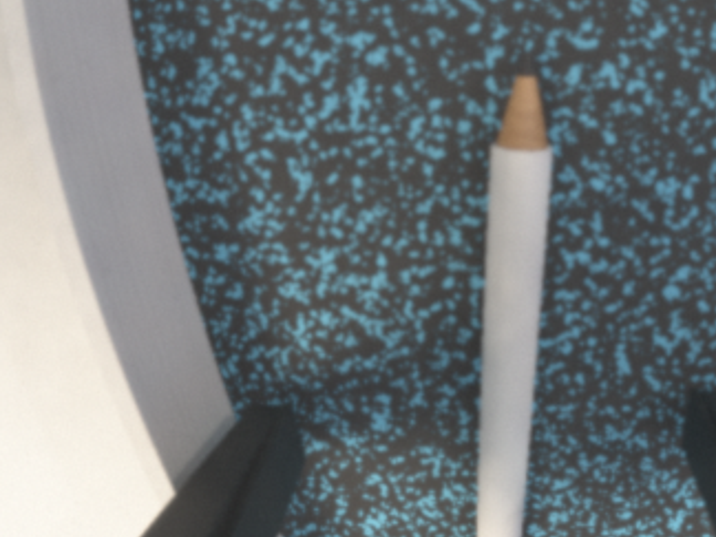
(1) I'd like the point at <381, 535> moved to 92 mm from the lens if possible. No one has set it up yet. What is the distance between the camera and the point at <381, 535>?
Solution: 119 mm
